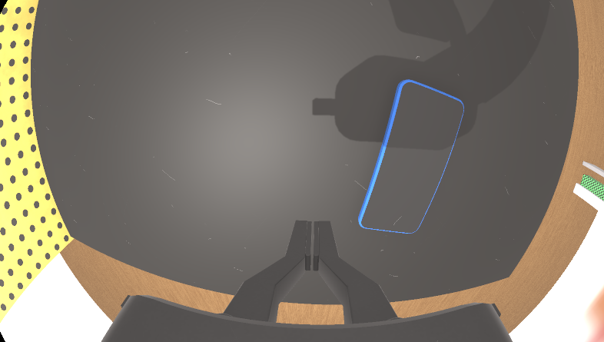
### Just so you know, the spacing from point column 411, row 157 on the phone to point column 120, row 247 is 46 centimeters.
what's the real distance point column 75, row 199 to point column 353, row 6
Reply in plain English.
Straight line: 52.3 centimeters.

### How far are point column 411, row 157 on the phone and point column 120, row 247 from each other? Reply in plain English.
That's given as 46 centimeters.

